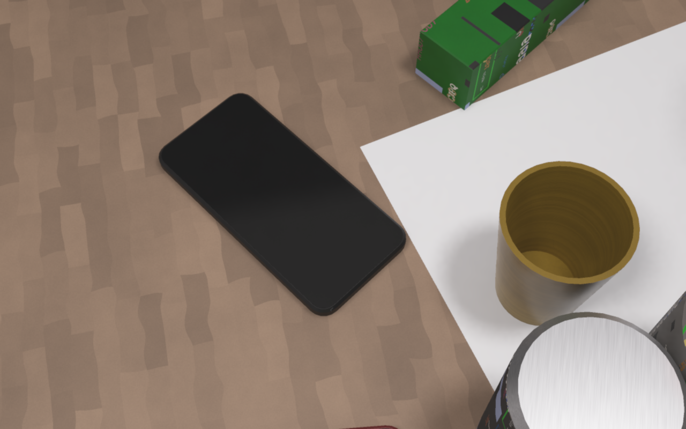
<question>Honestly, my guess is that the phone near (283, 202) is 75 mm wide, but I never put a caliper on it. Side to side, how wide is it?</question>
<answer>About 72 mm.</answer>
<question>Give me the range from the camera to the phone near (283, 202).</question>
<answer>About 504 mm.</answer>
